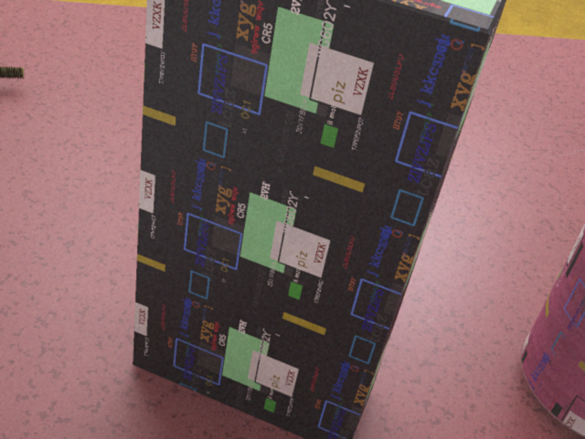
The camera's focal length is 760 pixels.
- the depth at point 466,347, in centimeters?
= 36.1
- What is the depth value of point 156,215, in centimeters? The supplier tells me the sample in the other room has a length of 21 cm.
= 26.8
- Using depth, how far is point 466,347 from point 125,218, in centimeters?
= 18.3
